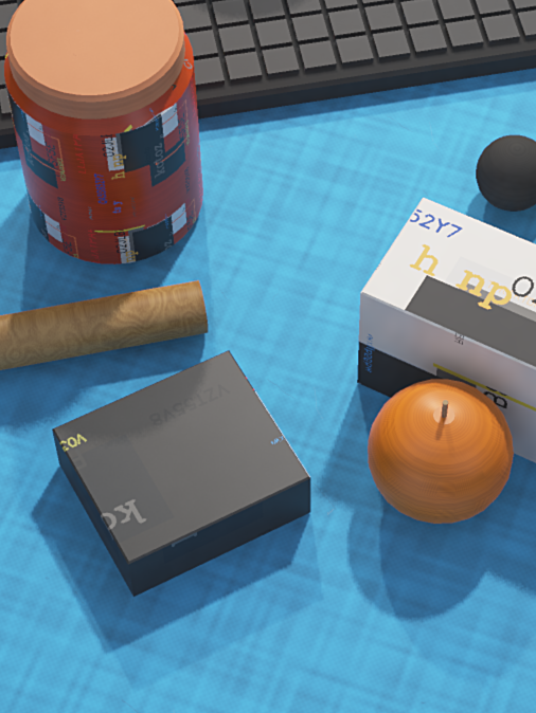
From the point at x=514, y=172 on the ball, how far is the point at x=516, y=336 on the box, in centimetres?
About 12.7 centimeters.
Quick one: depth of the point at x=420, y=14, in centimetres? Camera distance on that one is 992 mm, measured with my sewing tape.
99.2 centimeters.
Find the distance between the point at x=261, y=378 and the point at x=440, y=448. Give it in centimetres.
About 11.8 centimeters.
